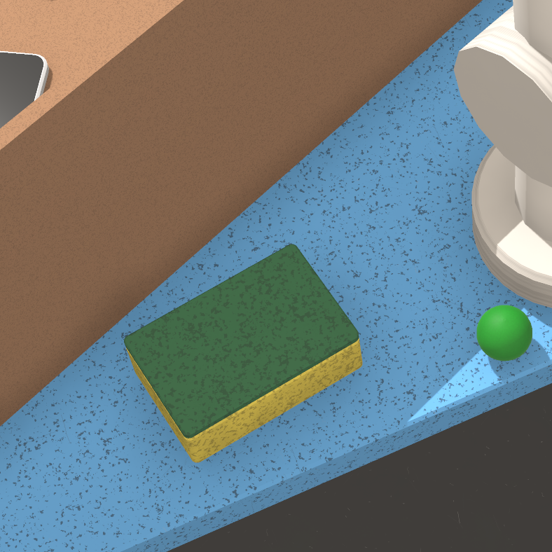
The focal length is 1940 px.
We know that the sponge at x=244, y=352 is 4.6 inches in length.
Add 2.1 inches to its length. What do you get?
6.7 inches
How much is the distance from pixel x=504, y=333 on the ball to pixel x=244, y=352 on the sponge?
about 5.8 inches
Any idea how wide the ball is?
about 1.3 inches
